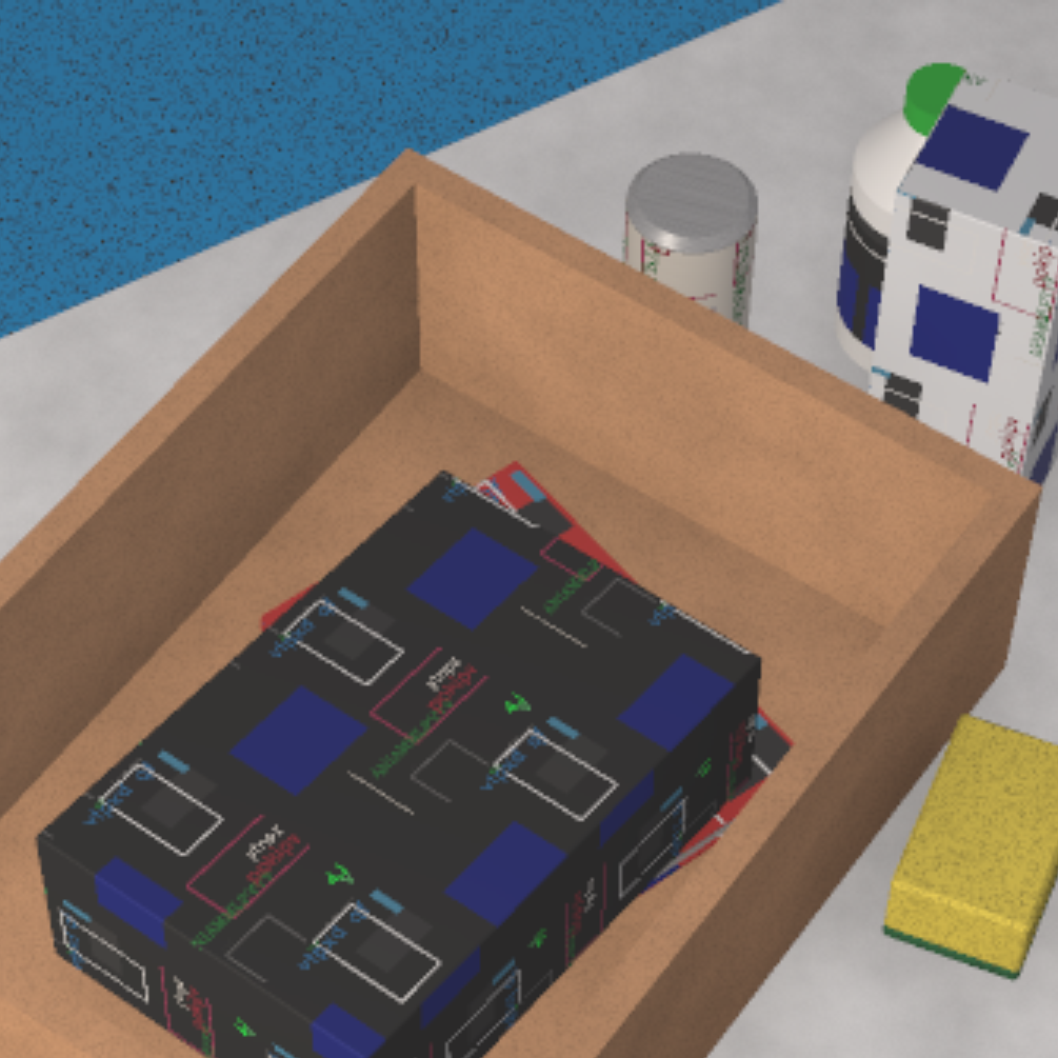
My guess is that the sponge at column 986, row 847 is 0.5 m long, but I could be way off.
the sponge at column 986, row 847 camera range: 1.3 m
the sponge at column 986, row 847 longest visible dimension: 0.1 m
